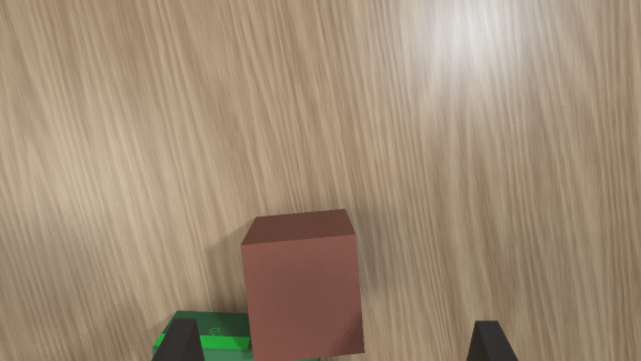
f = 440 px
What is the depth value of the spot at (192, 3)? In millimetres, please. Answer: Depth: 169 mm.
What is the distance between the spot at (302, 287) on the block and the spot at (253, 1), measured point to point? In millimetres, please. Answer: It's about 108 mm.
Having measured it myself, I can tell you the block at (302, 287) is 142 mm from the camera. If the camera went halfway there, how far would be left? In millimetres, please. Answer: It works out to 71 mm.
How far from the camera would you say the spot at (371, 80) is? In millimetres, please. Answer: Depth: 174 mm.
